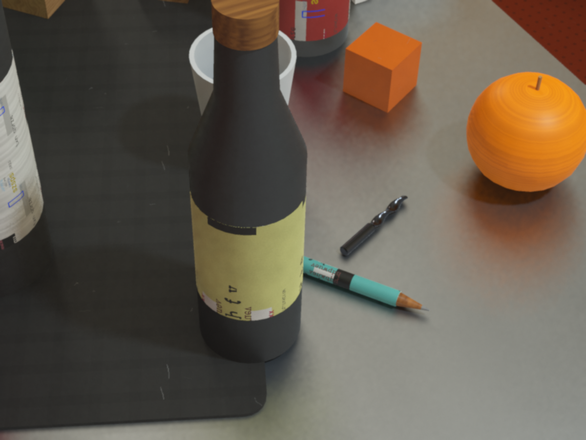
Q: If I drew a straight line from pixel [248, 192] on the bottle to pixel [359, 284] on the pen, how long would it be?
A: 157mm
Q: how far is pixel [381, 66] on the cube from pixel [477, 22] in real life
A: 137mm
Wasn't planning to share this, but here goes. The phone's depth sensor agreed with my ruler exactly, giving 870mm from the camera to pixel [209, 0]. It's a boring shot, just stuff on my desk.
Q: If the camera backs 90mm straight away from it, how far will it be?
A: 960mm
